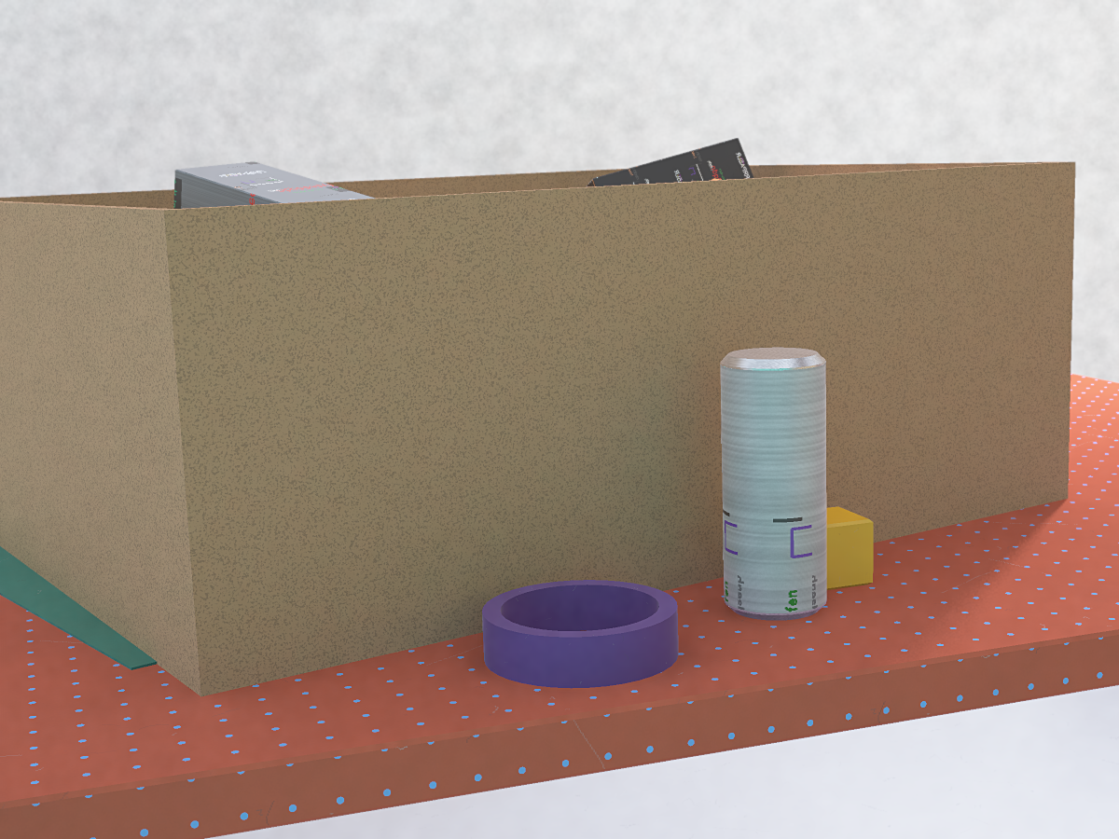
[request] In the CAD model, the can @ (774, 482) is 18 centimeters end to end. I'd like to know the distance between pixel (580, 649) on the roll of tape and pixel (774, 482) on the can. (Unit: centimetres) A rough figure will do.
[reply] approximately 19 centimeters
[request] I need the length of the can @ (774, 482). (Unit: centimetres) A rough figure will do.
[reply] 18 centimeters
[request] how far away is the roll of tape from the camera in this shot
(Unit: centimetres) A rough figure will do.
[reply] approximately 93 centimeters
